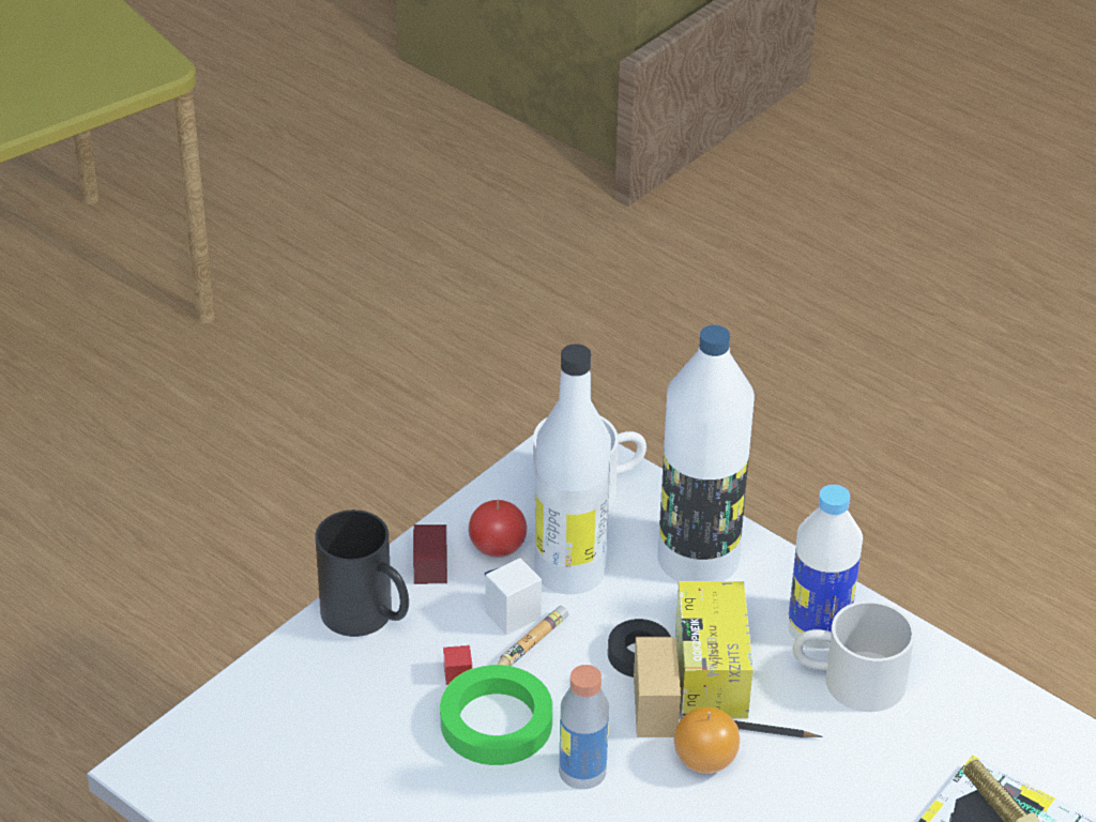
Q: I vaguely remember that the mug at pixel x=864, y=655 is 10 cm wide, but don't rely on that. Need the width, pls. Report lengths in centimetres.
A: 11 cm
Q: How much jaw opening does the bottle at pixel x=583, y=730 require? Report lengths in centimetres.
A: 5 cm
